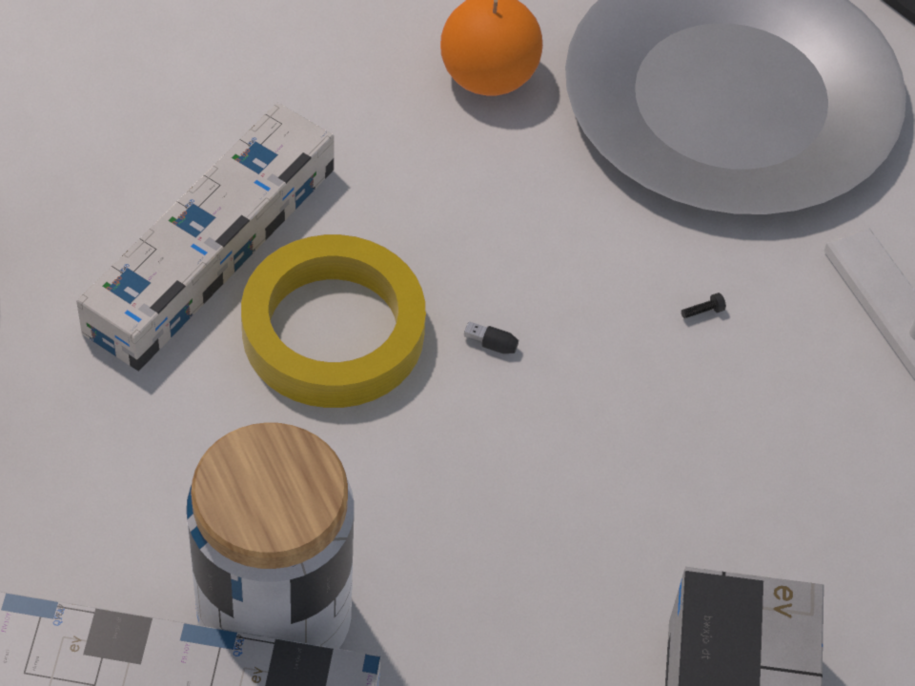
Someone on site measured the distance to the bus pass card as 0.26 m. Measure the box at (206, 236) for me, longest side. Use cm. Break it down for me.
Distance: about 128.9 cm
Edges: (98, 344), (317, 125)
Size in the image = sqrt((317 - 98)^2 + (344 - 125)^2) = 310 px
Focal length: about 2150 px
Actual size = distance * size in the image / focal length = 128.9 * 310 / 2150 = 18.6 cm
